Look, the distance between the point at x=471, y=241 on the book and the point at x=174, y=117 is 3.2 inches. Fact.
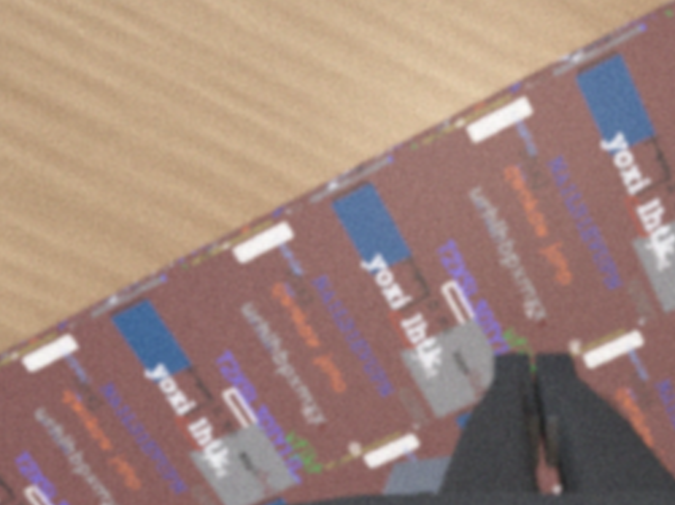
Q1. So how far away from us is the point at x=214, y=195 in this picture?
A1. 6.5 inches

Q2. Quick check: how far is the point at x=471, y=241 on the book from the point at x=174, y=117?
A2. 3.2 inches

